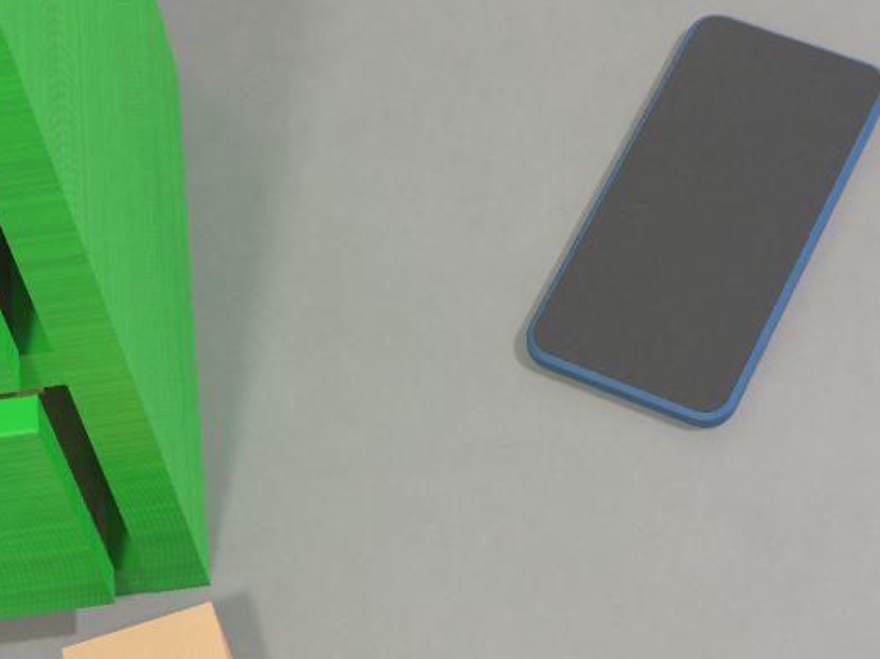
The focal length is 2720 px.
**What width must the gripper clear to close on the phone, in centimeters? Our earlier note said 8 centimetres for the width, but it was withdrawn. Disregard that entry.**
7.3

